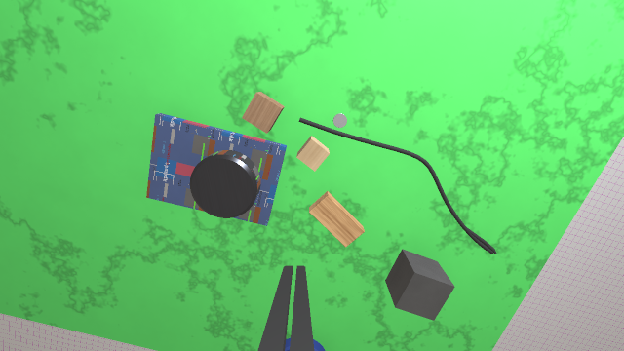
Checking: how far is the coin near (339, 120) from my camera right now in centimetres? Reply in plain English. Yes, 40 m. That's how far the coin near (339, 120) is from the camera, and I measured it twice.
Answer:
40 m can't be right. It looks like about 39.8 cm.
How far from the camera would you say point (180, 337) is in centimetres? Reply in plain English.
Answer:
Around 50.7 cm.
